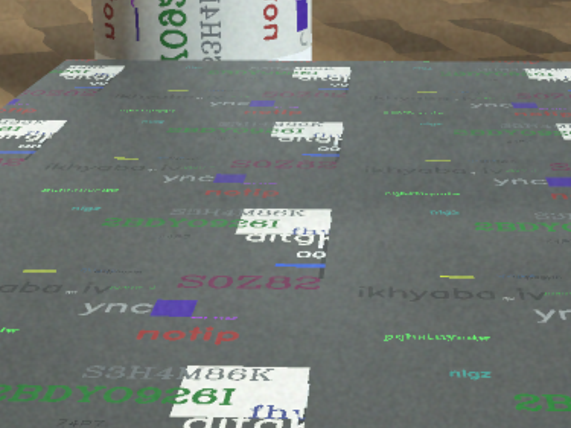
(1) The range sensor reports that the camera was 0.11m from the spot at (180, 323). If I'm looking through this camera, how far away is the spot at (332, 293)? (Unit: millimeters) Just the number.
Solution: 116
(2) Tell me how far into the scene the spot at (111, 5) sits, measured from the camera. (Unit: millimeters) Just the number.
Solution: 240
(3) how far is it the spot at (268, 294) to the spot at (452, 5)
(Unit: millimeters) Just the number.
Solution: 293
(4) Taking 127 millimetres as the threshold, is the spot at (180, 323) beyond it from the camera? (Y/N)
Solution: N
